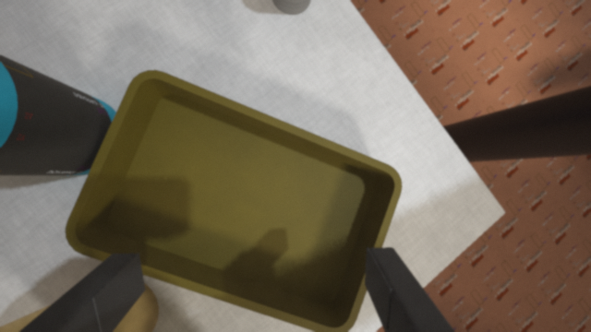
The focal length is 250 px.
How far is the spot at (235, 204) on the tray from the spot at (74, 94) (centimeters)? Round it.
12 centimetres
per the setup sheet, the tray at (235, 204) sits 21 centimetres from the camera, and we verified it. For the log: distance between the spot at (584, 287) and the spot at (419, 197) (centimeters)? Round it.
145 centimetres
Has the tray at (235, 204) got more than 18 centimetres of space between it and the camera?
Yes
